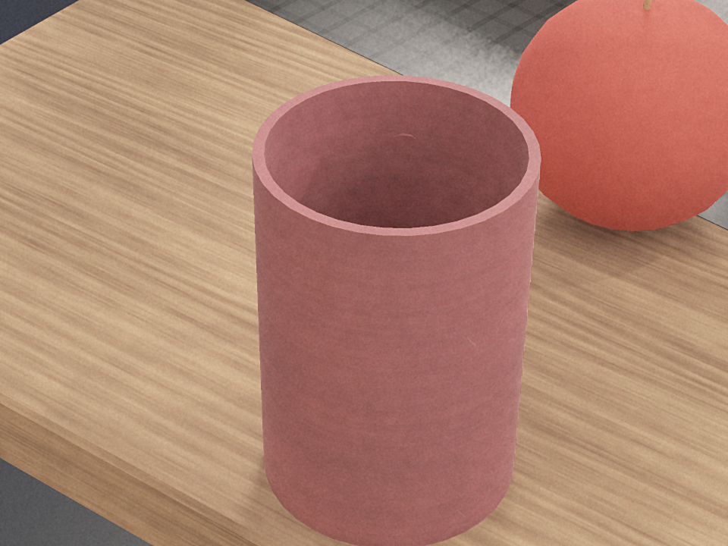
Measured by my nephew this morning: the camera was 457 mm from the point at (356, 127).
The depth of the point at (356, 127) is 457 mm.
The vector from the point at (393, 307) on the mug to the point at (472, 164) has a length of 66 mm.
